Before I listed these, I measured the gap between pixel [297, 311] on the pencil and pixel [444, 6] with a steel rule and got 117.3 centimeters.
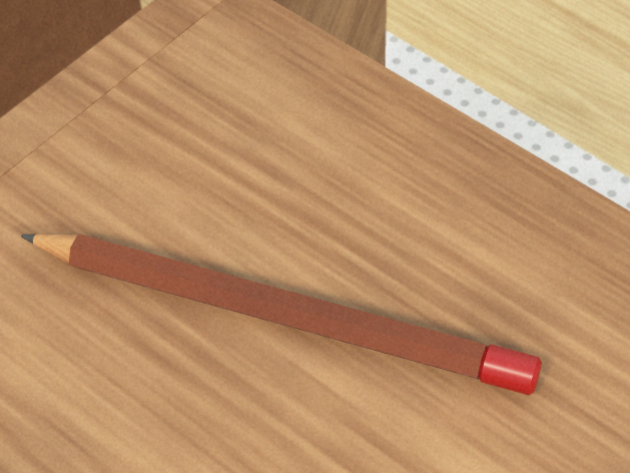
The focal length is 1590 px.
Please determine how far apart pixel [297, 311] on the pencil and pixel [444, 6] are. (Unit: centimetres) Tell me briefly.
The stated value is 117.3 centimeters.
